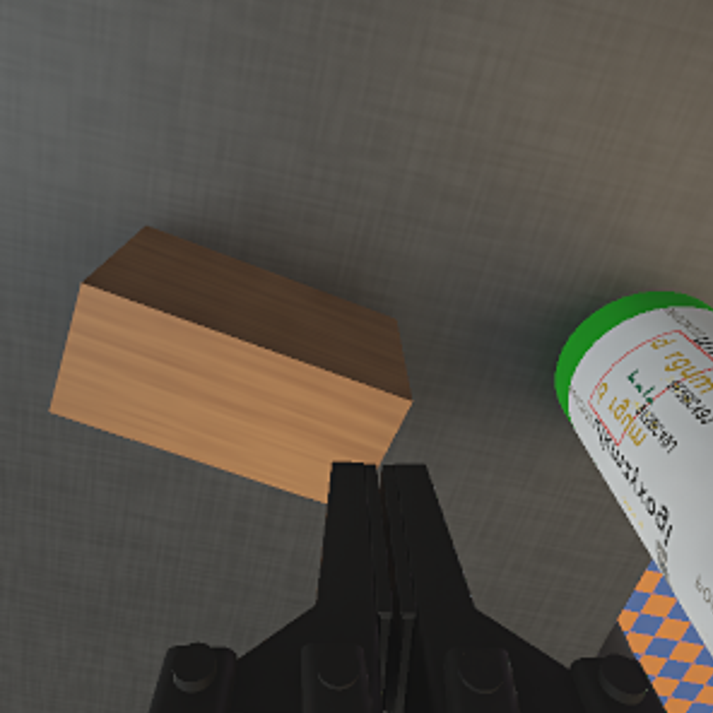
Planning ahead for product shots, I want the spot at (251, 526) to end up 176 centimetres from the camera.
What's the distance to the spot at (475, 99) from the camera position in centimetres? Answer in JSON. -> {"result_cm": 19}
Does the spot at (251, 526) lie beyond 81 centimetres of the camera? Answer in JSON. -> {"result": false}
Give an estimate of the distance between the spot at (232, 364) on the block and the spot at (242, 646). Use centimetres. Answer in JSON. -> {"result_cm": 20}
